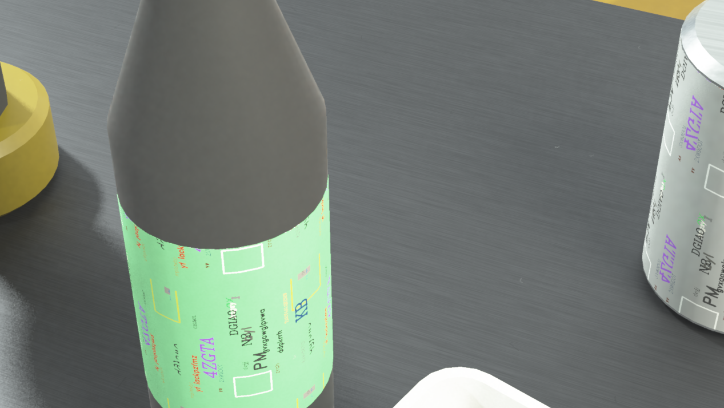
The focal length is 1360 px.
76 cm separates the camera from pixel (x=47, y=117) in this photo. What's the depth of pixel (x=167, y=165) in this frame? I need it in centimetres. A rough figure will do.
48 cm
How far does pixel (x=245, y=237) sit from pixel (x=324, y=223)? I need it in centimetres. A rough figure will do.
4 cm
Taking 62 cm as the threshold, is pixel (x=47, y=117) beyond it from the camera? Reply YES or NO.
YES
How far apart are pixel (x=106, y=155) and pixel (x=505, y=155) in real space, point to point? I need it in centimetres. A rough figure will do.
23 cm
